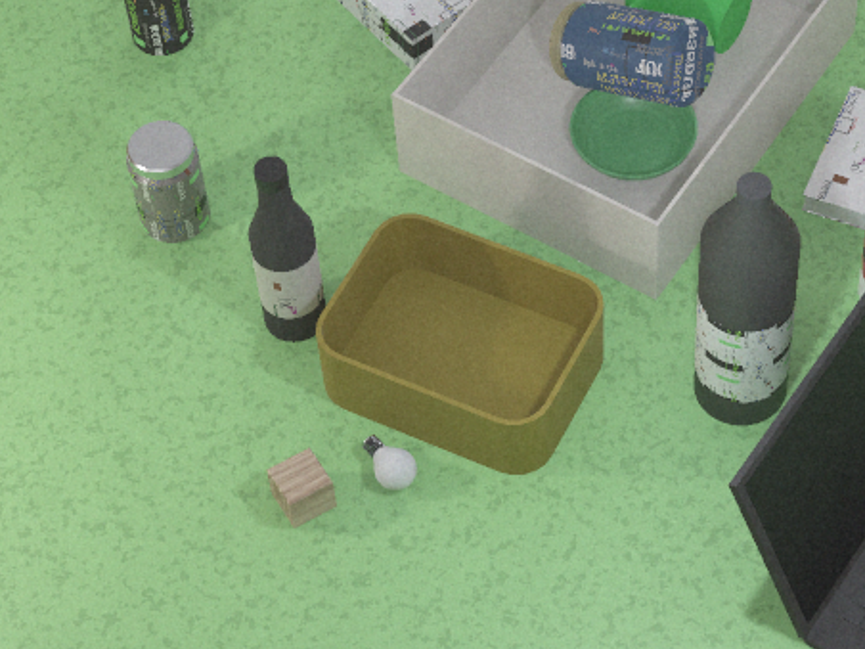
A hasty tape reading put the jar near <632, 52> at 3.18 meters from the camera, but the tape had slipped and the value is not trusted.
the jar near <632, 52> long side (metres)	0.16
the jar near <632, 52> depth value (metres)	2.53
